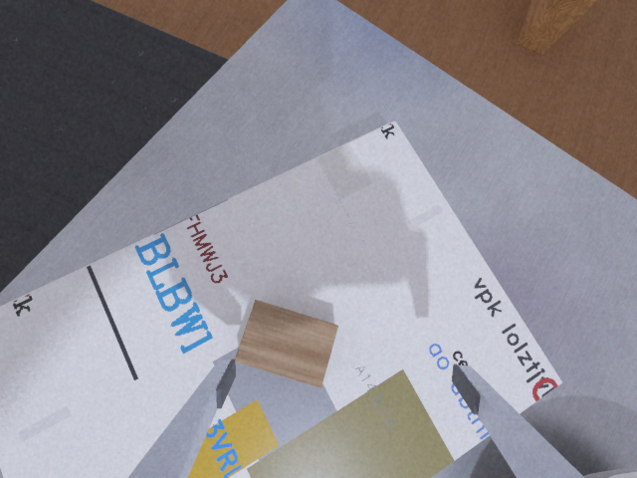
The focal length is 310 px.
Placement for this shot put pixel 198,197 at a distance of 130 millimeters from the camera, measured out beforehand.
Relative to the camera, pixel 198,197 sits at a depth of 130 millimeters.
